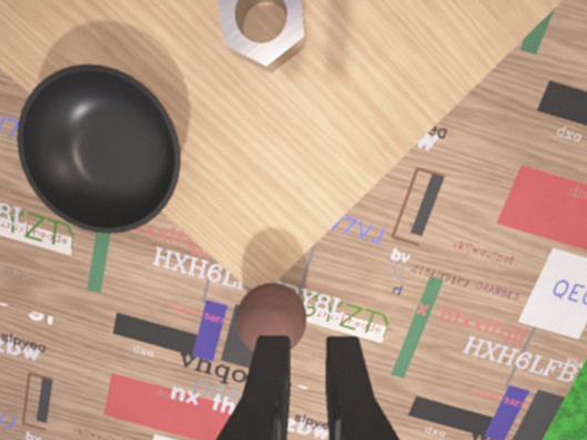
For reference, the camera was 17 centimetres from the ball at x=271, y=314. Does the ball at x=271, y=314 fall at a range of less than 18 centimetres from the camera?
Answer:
Yes.
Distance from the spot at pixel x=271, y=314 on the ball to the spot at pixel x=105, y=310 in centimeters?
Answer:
11 centimetres
